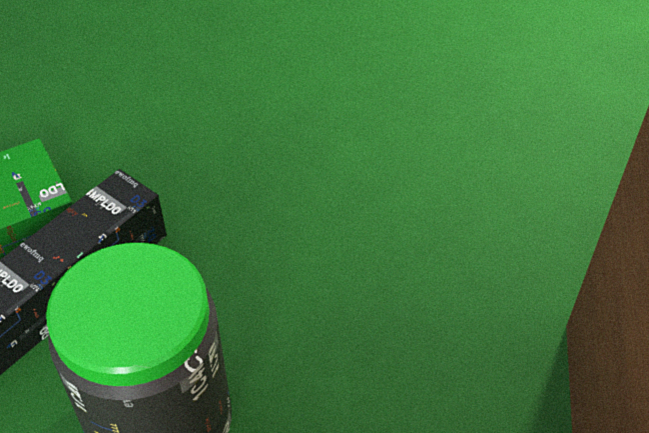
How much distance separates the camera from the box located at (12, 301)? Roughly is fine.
Depth: 0.53 m.
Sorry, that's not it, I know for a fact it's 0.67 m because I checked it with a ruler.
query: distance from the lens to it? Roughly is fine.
No need to estimate: it's 0.67 m.
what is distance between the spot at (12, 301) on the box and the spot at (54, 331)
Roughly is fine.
Straight line: 0.15 m.
